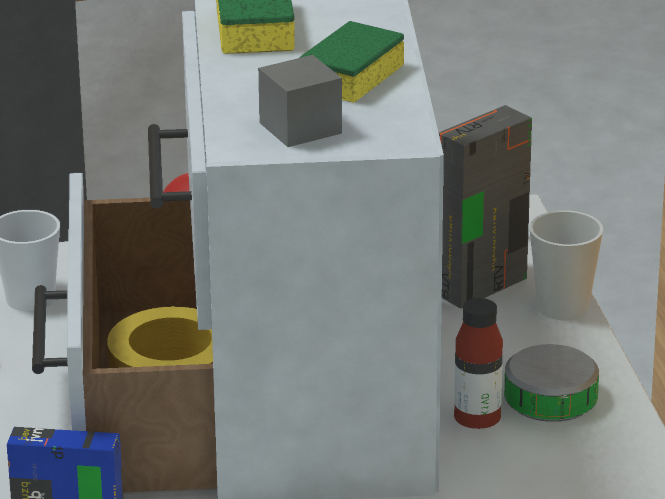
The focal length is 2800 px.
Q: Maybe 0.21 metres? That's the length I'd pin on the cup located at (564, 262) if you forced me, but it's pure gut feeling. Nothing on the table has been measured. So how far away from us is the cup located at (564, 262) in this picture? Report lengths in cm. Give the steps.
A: True span ≈ 10.5 cm
Edges: (566, 210), (566, 319)
Span in the image = 319 − 210 = 109 px
Distance from the camera = focal length × true span / span in the image = 2800 × 10.5 / 109 = 269.7 cm
